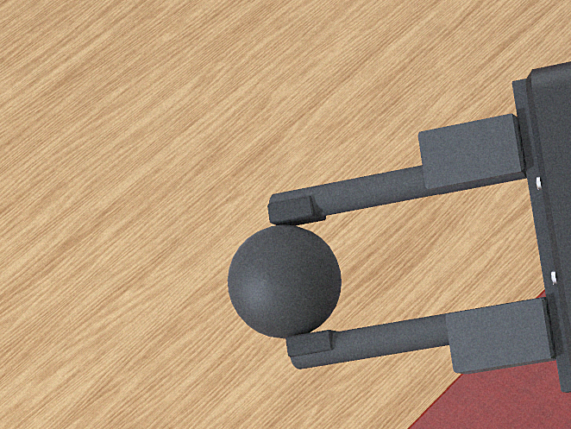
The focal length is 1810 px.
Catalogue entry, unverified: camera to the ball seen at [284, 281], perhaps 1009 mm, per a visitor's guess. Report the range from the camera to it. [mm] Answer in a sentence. Relative to the camera, the ball seen at [284, 281] sits at a depth of 659 mm.
